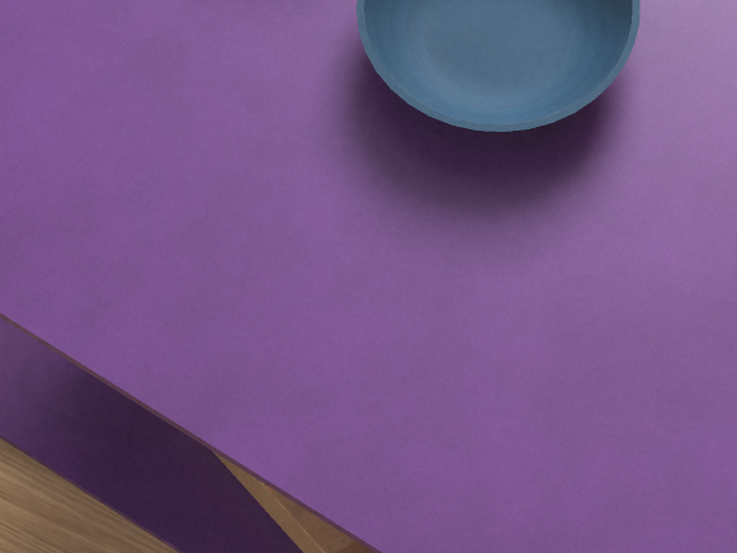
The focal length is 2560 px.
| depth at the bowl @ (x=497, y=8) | 1010 millimeters |
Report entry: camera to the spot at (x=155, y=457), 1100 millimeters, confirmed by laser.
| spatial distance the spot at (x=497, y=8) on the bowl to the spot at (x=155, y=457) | 259 millimeters |
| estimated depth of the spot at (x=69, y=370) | 1118 millimeters |
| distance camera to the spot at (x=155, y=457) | 1100 millimeters |
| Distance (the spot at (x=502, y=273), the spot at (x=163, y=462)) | 228 millimeters |
